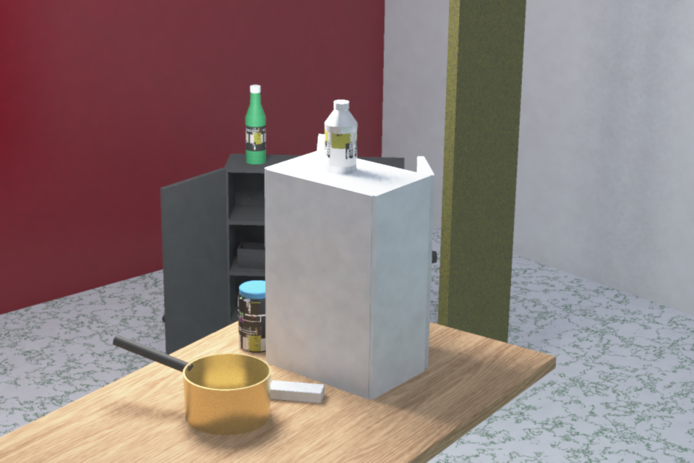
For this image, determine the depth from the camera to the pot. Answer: Approx. 2.78 m.
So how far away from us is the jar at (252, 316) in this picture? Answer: Approx. 2.98 m.
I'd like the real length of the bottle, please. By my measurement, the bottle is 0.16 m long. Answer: 0.16 m.
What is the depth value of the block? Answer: Approx. 3.01 m.
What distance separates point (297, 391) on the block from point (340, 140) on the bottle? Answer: Approx. 0.55 m.
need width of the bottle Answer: Approx. 0.07 m.
